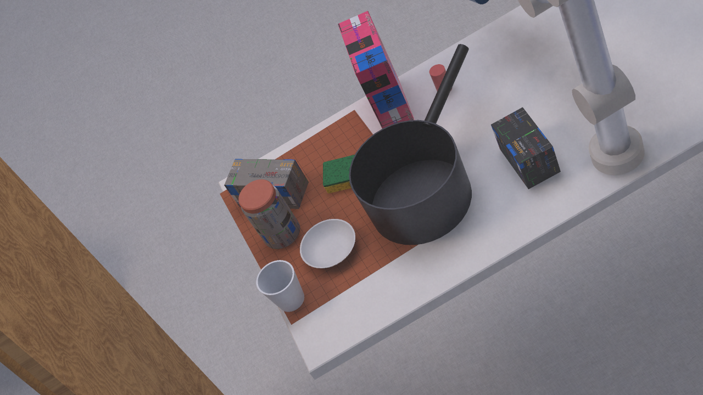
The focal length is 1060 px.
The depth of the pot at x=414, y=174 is 1.99 m.
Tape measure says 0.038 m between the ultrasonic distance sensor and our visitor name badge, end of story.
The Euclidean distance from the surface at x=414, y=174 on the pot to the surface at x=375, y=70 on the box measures 0.21 m.
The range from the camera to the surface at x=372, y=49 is 1.95 m.
